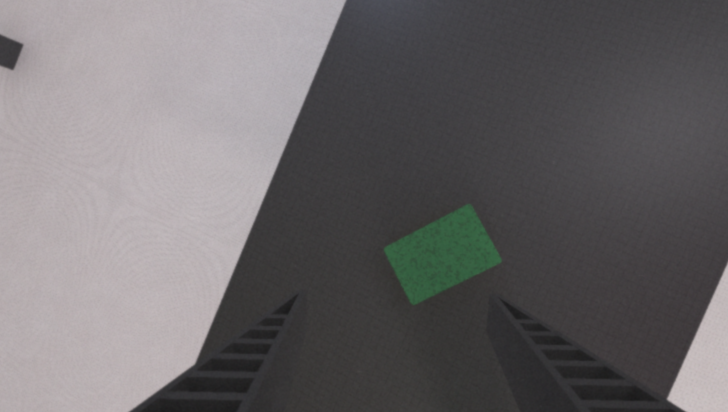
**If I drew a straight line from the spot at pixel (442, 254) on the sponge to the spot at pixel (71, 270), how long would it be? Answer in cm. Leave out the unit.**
156.1

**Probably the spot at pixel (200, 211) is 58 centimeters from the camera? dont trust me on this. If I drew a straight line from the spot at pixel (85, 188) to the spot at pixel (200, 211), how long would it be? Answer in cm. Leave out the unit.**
48.9

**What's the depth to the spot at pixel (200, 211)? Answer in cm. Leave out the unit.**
133.3

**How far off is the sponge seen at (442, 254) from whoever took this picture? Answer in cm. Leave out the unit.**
41.4

